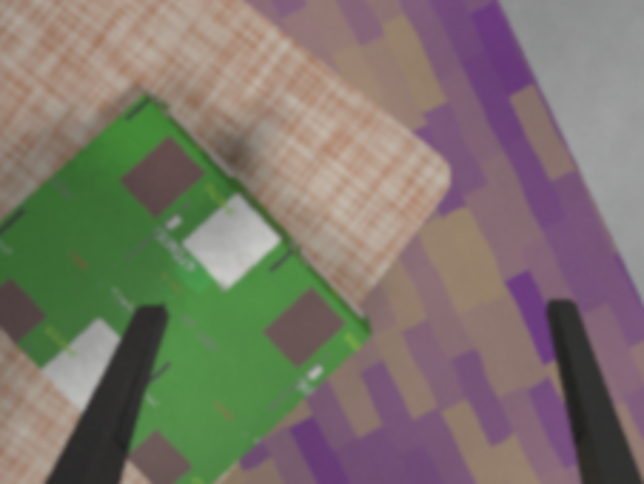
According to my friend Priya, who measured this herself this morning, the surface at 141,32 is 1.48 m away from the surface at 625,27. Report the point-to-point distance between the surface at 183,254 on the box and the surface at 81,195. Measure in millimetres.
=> 67 mm
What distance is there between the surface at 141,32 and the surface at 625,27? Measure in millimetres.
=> 1480 mm
